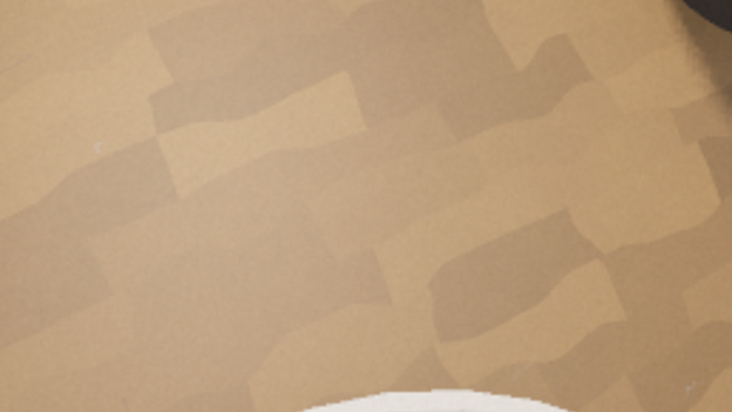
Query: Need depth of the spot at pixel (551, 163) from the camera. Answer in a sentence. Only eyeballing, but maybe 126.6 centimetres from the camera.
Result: The camera is 17.4 centimetres from the spot at pixel (551, 163).
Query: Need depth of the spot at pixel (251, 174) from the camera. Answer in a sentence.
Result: Its depth is about 16.1 centimetres.
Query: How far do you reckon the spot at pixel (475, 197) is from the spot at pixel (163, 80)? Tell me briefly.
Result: Straight line: 6.3 centimetres.
